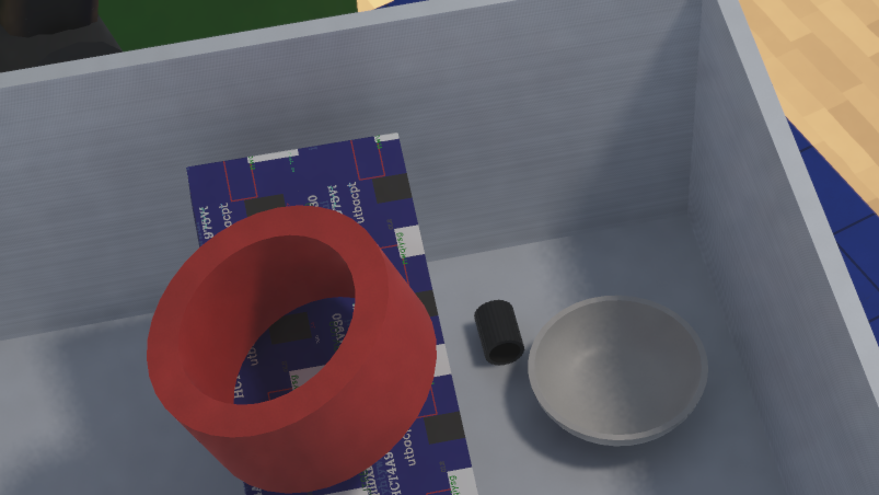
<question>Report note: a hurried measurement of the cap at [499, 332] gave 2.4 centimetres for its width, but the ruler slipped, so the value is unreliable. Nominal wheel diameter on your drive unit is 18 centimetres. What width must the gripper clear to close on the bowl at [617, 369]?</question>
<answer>8.2 centimetres.</answer>
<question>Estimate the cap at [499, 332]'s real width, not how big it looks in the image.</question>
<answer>1.9 centimetres.</answer>
